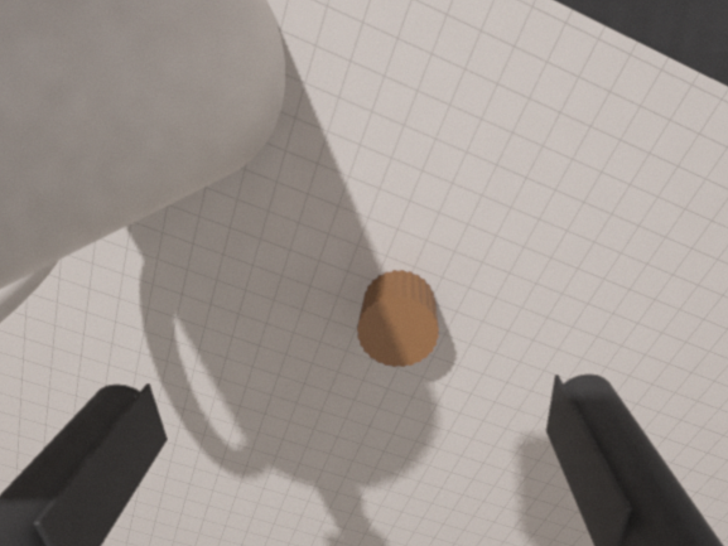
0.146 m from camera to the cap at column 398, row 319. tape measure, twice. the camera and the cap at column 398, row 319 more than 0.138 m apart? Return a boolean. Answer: true
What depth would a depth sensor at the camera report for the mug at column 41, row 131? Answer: 0.052 m
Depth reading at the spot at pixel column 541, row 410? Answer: 0.183 m
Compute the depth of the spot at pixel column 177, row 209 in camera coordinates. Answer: 0.163 m
